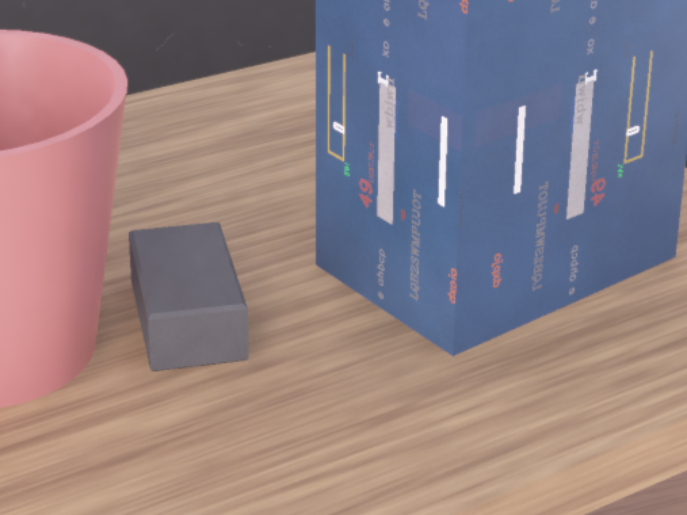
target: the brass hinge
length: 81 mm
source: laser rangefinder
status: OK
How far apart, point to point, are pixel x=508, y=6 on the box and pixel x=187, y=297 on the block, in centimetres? 11.8 cm
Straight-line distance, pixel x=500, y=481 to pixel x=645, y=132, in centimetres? 12 cm
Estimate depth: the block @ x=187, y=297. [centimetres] 45.6 cm
